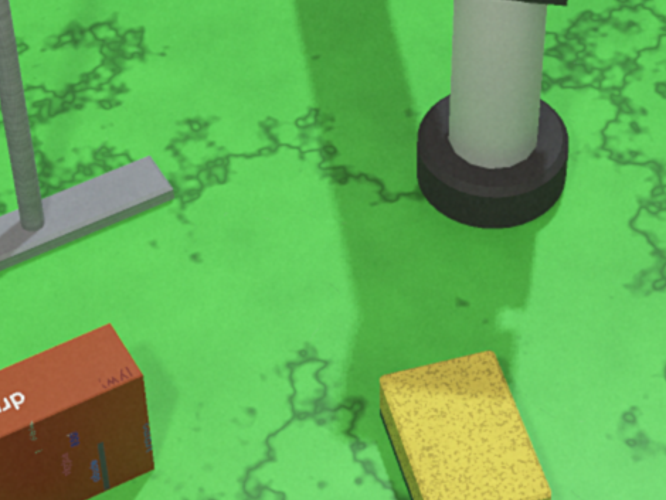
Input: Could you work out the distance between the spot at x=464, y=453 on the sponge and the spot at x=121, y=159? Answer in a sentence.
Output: That's roughly 0.3 metres.
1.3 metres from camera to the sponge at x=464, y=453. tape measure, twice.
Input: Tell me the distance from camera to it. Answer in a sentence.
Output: That's given as 1.3 metres.
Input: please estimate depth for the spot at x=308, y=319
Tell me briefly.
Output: Depth: 1.4 metres.
